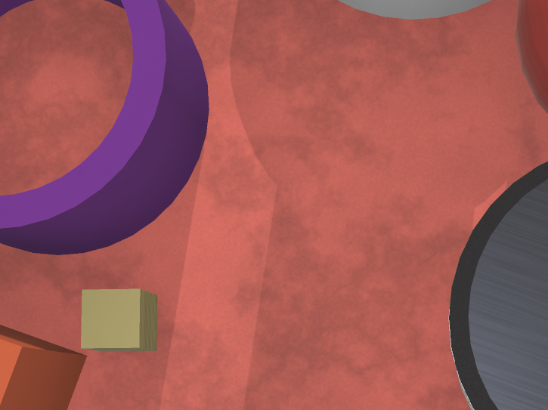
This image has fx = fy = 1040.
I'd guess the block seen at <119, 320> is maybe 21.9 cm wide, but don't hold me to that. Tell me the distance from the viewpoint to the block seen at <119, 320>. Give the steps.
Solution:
True size ≈ 2.2 cm
Opposite edges: (82, 320), (156, 320)
Apparent size = 156 − 82 = 74 px
Distance = focal length × true size / apparent size = 1040 × 2.2 / 74 = 30.9 cm
